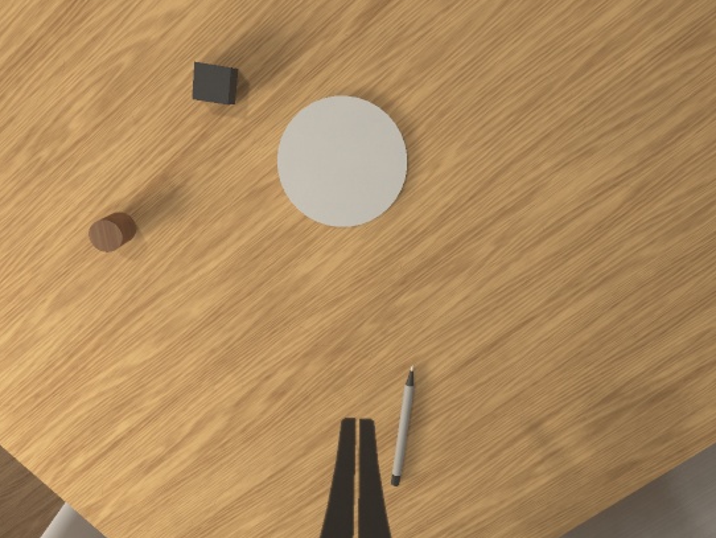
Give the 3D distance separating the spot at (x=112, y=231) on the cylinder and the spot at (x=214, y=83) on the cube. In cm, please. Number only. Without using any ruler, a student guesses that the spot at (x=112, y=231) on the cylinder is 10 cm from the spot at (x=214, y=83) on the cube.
11.9
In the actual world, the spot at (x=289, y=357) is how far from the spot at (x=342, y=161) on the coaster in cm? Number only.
15.4
